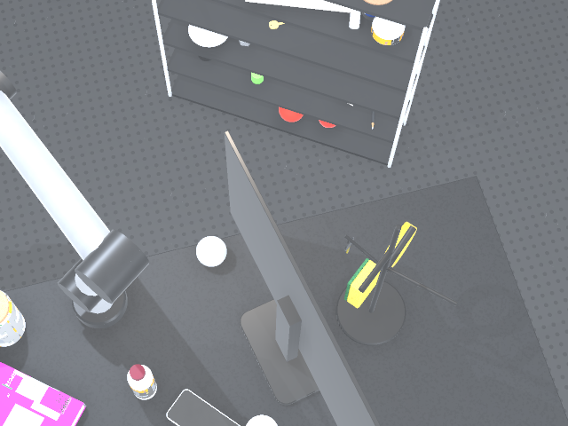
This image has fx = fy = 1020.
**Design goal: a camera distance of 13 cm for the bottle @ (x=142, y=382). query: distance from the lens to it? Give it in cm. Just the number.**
202

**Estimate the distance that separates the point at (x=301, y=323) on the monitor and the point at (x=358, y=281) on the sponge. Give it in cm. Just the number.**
15

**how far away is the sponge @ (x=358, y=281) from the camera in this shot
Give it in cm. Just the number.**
185

